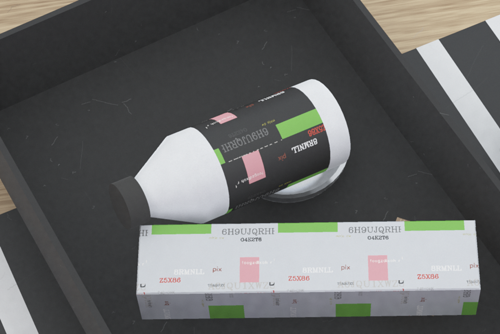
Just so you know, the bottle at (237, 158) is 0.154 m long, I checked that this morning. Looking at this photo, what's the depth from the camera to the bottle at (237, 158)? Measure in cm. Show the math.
Physical span ≈ 15.4 cm (your figure)
Opposite edges: (114, 208), (343, 115)
Span in the image = √((343 − 114)² + (208 − 115)²) = 247 px
Focal length ≈ 1520 px
Distance = focal length × physical span / span in the image = 1520 × 15.4 / 247 = 94.8 cm
